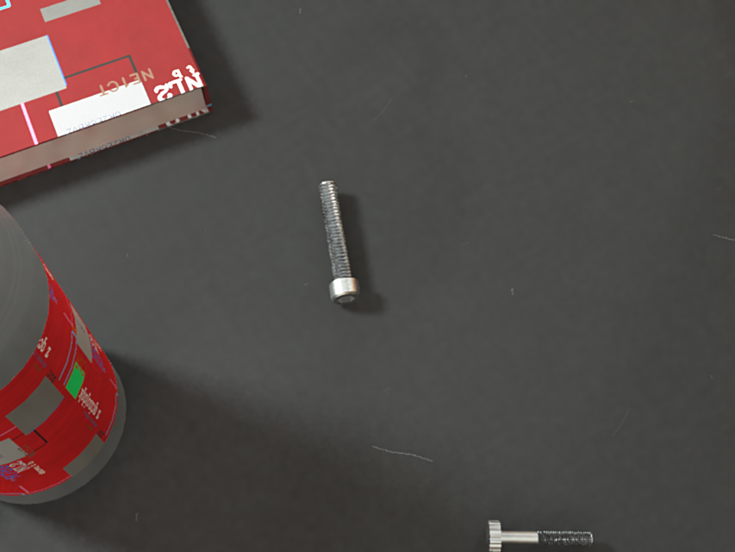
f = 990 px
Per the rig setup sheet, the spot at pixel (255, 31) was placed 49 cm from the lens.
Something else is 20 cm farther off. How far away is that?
69 cm

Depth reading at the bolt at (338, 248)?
42.8 cm

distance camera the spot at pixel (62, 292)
33.3 cm

